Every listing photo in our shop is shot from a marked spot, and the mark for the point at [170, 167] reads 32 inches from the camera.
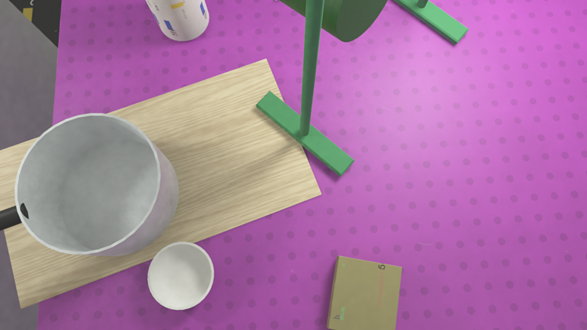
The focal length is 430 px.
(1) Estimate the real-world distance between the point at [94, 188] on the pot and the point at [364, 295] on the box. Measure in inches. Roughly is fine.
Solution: It comes to 22 inches.
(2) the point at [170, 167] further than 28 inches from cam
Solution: yes
